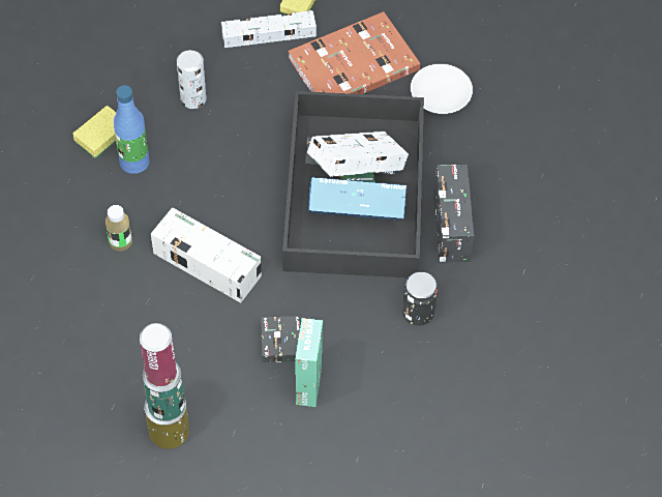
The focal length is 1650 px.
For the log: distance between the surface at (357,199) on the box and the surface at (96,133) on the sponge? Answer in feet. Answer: 1.9 feet
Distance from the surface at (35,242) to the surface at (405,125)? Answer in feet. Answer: 2.6 feet
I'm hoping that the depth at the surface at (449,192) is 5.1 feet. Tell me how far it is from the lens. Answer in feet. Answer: 10.4 feet
